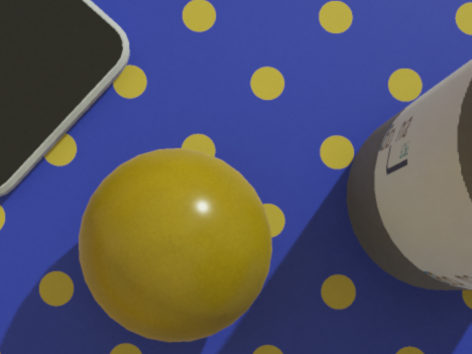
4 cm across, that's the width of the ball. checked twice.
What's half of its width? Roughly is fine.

2 cm

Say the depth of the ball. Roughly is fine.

19 cm

